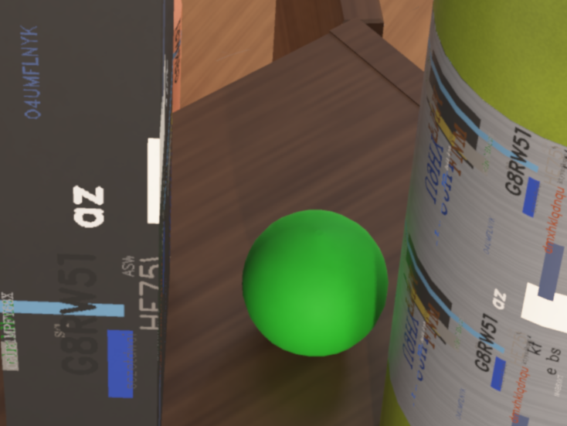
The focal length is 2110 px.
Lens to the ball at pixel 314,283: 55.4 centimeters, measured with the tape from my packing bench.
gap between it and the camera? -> 55.4 centimeters.
